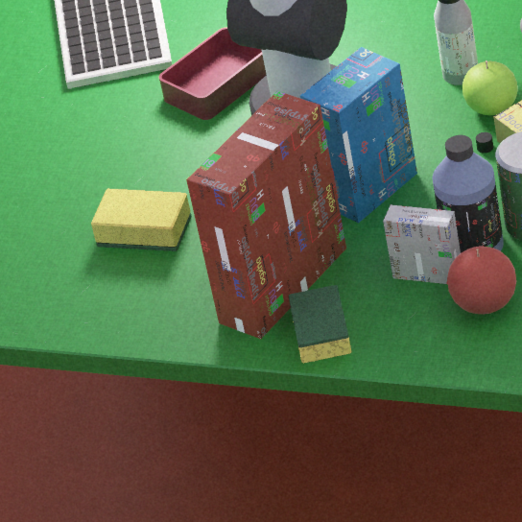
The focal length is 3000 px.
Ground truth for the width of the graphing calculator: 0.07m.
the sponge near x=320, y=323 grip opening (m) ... 0.05
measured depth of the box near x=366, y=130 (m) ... 3.37
